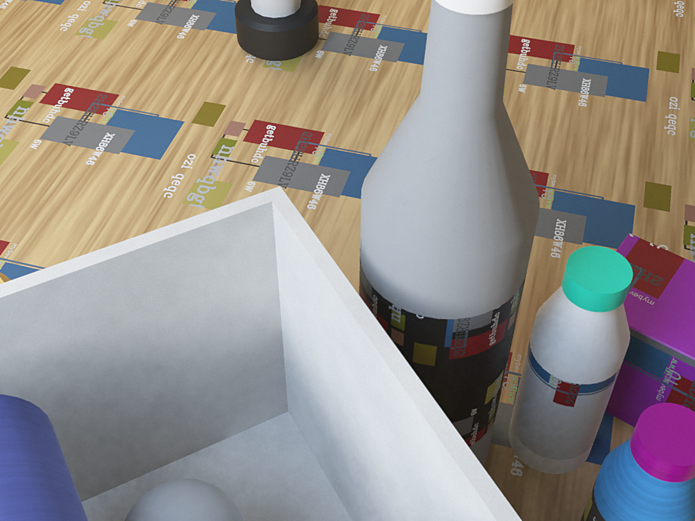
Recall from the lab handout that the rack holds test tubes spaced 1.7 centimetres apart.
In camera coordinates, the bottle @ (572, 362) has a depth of 44.5 centimetres.
